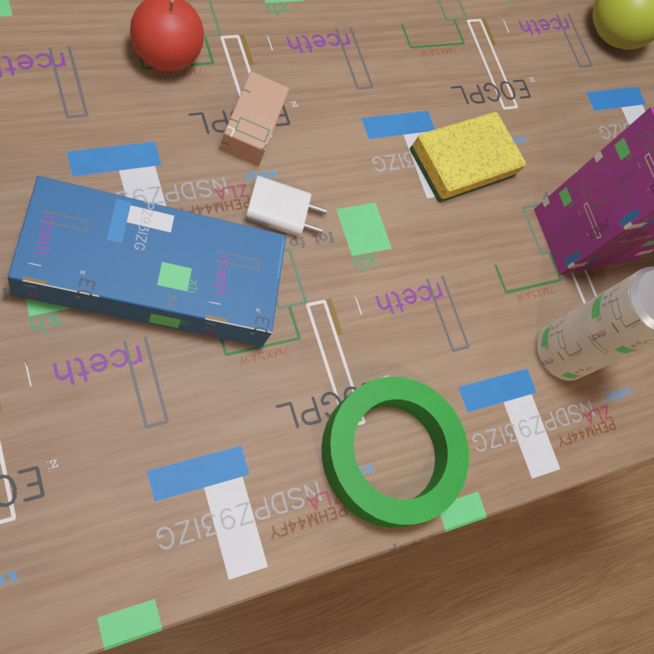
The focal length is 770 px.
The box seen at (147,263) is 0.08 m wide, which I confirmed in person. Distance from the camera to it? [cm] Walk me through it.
Actual span ≈ 8.0 cm (as stated)
Edges: (136, 320), (163, 205)
Span in pixels = √((163 - 136)² + (320 - 205)²) = 118 px
Distance = focal length × actual span / span in pixels = 770 × 8.0 / 118 = 52.2 cm
